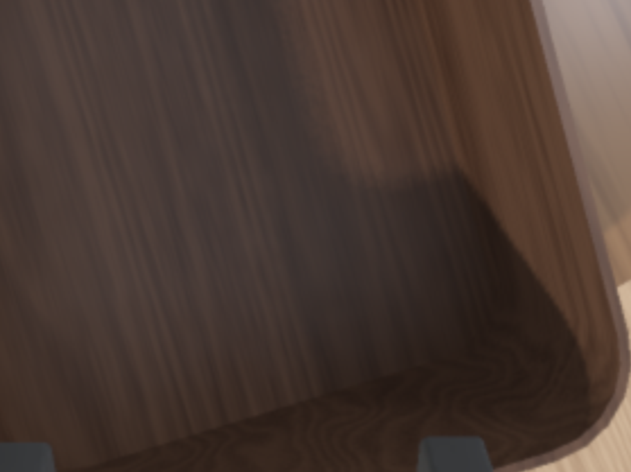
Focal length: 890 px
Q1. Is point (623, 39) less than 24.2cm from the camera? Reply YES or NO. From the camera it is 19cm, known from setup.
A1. YES.

